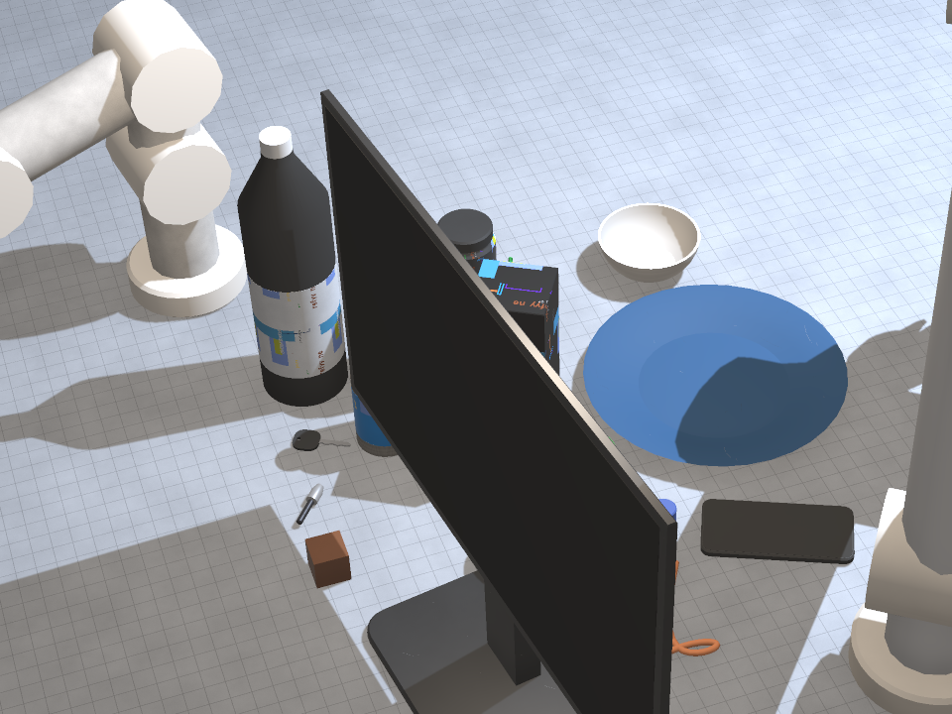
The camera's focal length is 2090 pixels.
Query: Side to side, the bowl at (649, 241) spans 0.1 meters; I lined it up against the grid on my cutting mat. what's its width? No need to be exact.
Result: 0.1 meters.
